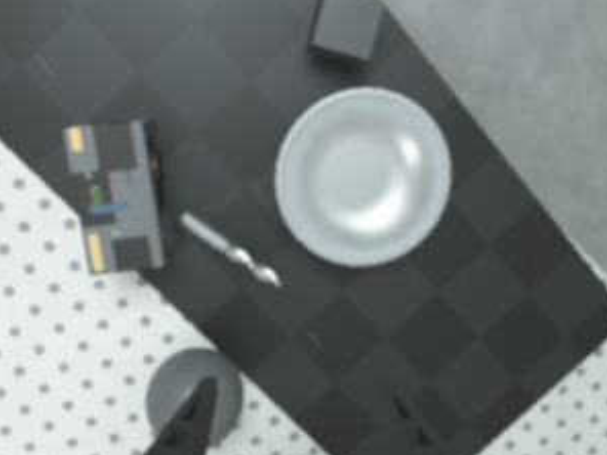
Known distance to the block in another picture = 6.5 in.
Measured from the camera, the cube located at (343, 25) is 12.4 in away.
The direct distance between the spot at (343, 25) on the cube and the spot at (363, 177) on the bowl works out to 4.3 in.
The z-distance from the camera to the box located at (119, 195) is 11.7 in.
